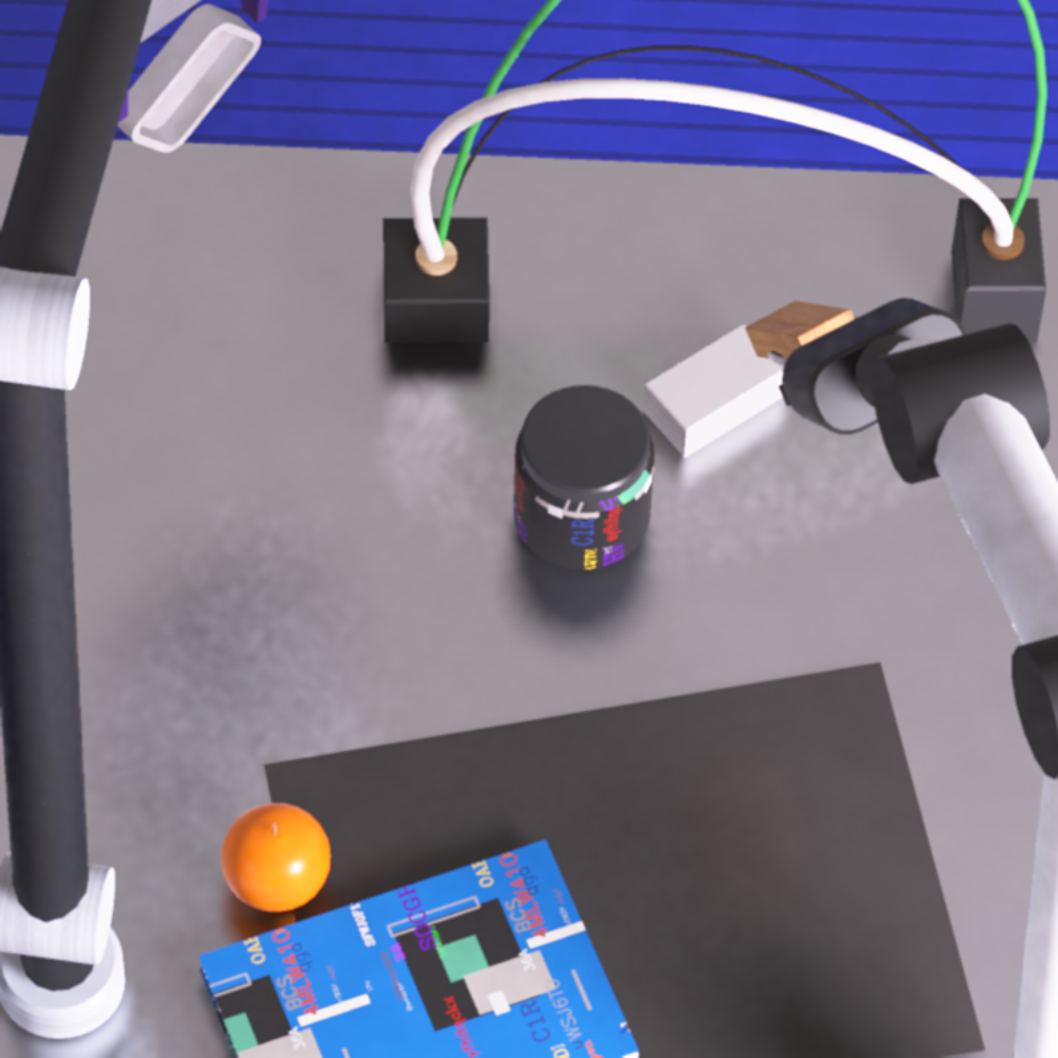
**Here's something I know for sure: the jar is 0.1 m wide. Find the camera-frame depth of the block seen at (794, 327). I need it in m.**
3.7 m

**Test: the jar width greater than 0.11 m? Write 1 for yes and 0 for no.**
0

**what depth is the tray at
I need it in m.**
3.82 m

